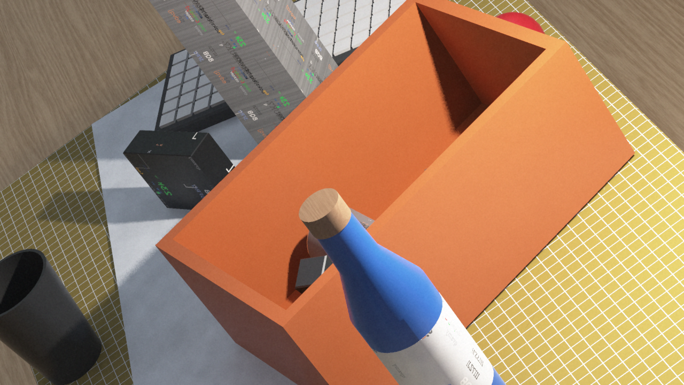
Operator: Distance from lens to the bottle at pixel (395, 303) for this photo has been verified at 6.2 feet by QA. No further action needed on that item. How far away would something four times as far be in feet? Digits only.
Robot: 24.8
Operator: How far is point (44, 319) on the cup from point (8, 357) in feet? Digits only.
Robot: 6
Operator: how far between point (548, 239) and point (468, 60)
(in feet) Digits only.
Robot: 0.8
